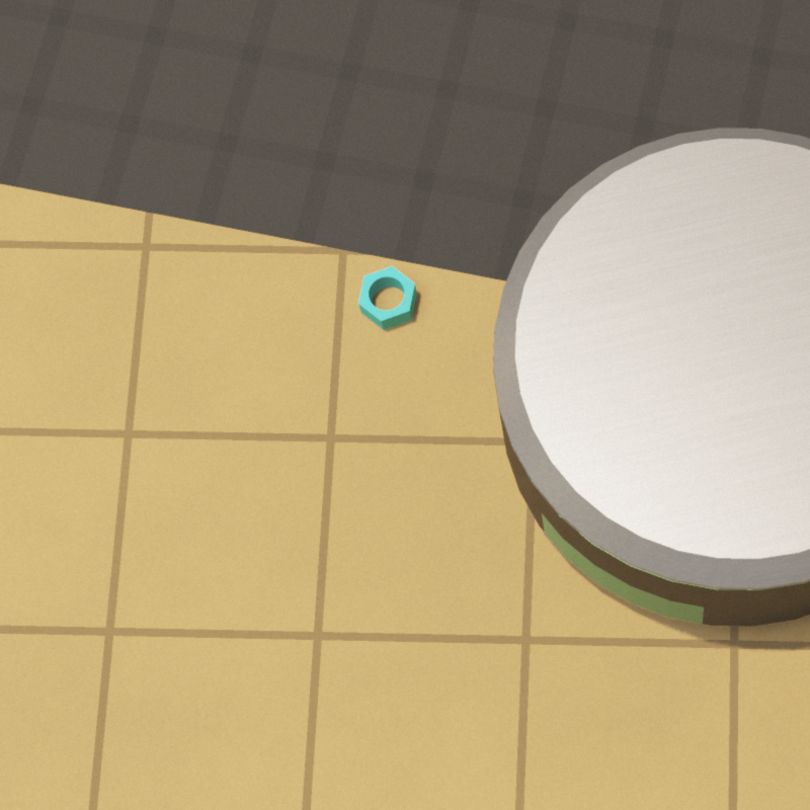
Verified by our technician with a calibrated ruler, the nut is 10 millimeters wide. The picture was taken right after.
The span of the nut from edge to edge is 10 millimeters.
